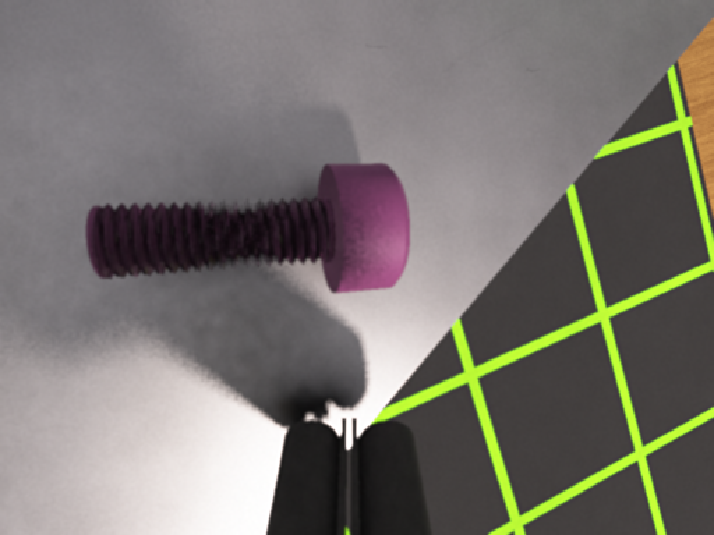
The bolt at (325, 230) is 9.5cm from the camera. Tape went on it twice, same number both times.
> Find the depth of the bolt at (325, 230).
No need to estimate: it's 9.5cm.
